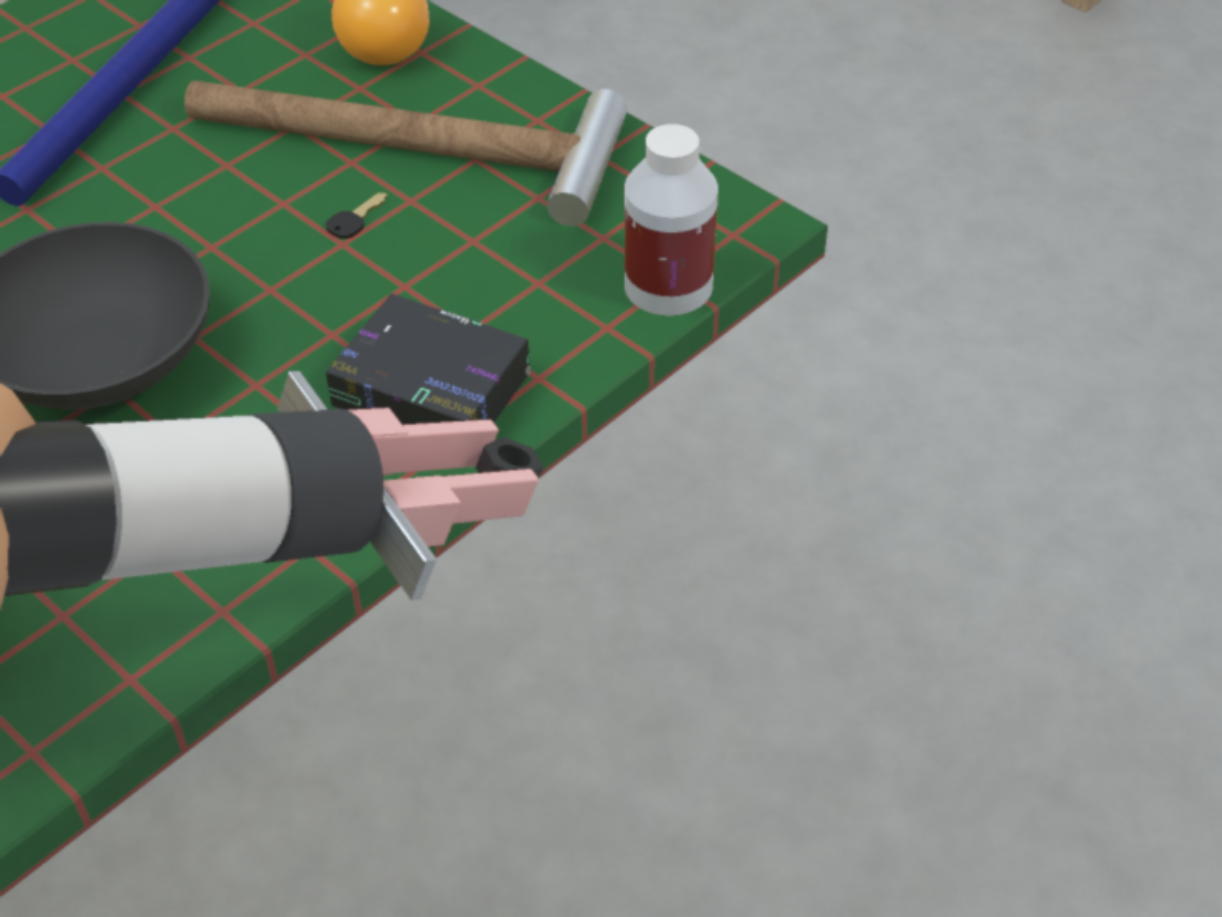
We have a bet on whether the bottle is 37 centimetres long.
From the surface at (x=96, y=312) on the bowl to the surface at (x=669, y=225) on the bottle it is 35 centimetres.
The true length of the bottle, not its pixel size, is 12 centimetres.
